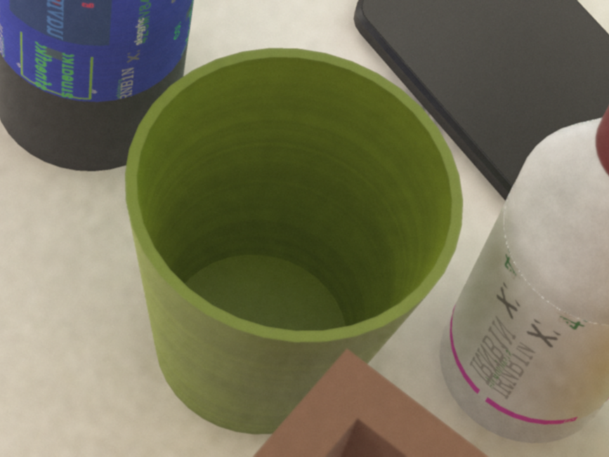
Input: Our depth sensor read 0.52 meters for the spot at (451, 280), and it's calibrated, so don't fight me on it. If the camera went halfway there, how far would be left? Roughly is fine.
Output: 0.26 meters.
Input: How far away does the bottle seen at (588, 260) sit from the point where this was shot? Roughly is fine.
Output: Roughly 0.41 meters.
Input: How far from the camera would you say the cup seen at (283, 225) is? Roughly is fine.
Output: Roughly 0.5 meters.
